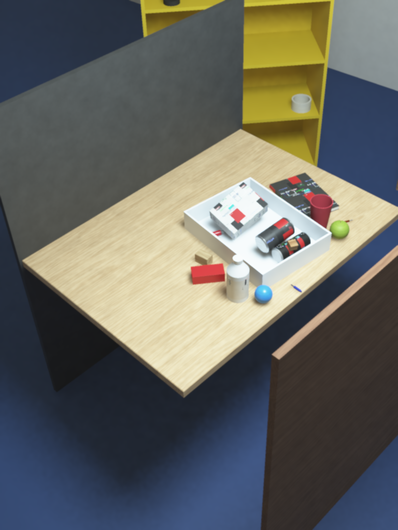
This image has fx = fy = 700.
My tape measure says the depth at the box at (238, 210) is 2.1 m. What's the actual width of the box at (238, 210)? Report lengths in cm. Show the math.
Depth ~ 210.0 cm, as given
Opposite edges: (220, 226), (257, 194)
Size in pixels = sqrt((257 - 220)**2 + (226 - 194)**2) = 49 px
Physical size = depth * size in pixels / focal length = 210.0 * 49 / 700 = 14.7 cm
